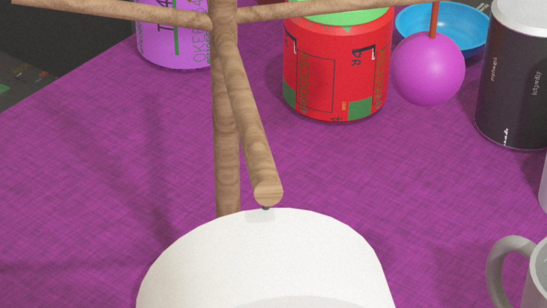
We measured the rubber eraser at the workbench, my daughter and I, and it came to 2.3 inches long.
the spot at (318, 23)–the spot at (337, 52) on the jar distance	1 inch
